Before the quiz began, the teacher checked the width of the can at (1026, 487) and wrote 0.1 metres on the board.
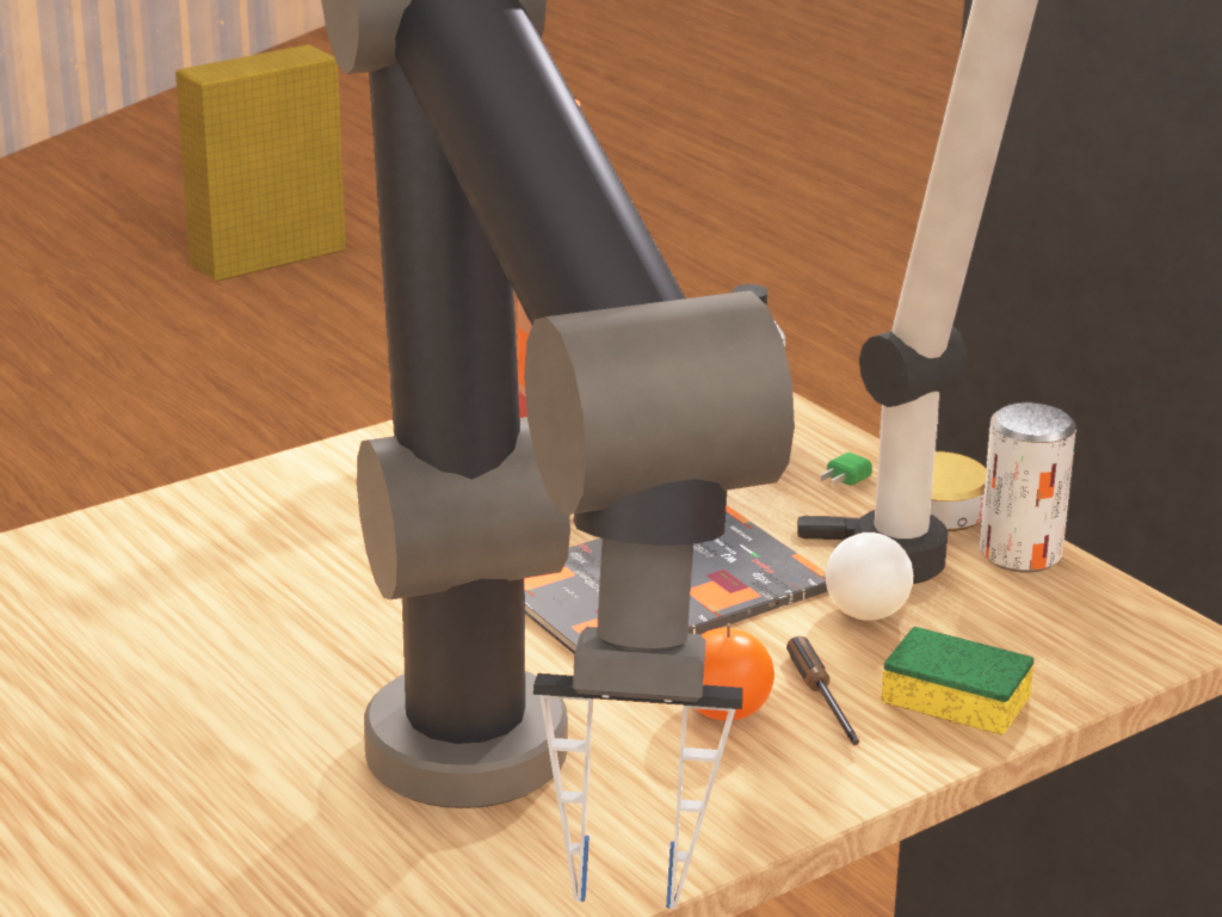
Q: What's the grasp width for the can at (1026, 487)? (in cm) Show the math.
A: Real size = 10.0 cm (given)
There's nothing to calculate: the width is 10.0 cm.
